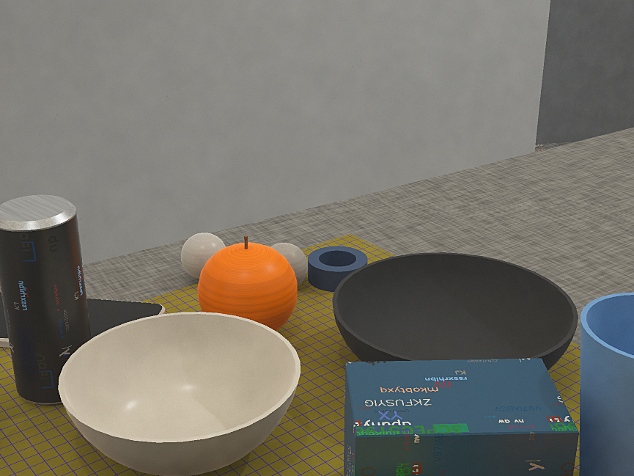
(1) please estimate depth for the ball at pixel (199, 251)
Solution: 0.754 m
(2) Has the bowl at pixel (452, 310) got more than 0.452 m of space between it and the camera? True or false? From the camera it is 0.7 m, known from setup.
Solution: true
